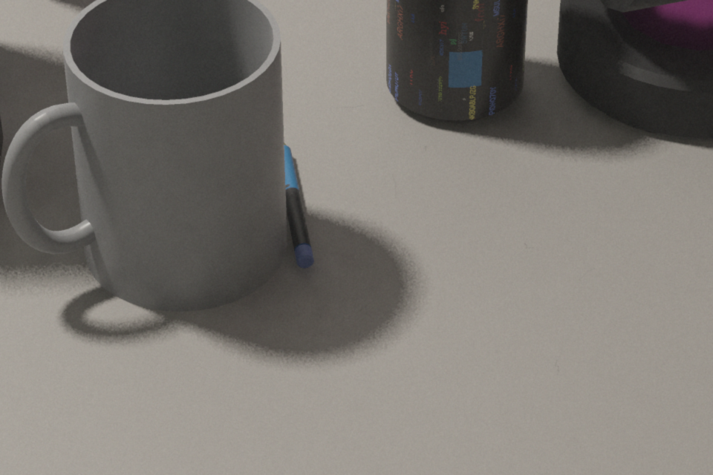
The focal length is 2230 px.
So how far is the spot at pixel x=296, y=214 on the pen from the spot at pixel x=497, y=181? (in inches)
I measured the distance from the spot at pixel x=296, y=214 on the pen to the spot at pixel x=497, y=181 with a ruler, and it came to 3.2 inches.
3.2
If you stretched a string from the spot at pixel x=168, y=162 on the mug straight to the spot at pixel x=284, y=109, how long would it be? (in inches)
5.6
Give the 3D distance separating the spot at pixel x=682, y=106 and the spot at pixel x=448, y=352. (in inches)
6
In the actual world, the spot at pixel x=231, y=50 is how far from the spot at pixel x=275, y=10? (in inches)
5.6
